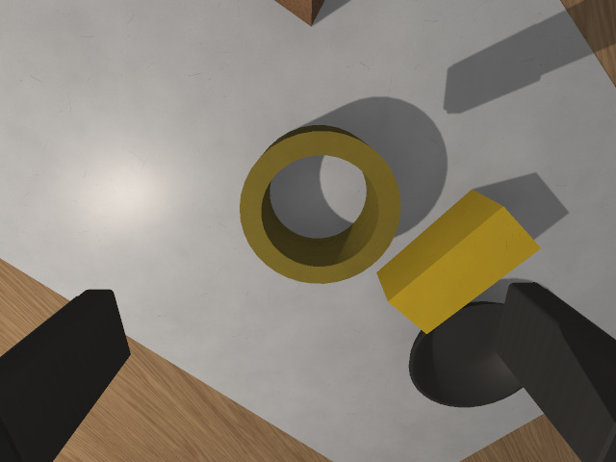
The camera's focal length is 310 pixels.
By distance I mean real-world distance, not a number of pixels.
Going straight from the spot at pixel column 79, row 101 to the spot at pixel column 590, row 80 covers 36 centimetres.
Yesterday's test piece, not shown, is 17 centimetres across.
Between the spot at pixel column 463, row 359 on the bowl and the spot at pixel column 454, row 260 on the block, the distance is 14 centimetres.
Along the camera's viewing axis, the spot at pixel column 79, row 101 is 22 centimetres out.
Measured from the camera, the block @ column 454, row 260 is 22 centimetres away.
